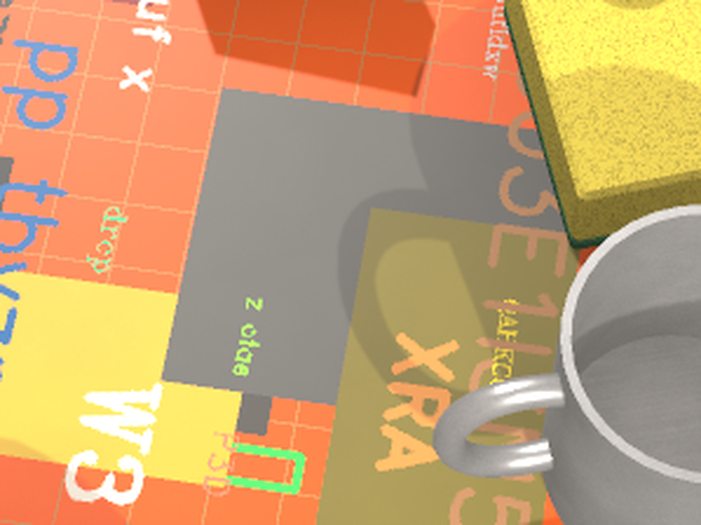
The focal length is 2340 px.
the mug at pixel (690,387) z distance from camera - 29.4 in.
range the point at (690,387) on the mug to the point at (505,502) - 2.8 in.
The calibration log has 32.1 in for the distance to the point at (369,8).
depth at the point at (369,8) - 32.1 in.
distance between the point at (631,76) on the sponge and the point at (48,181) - 7.8 in.
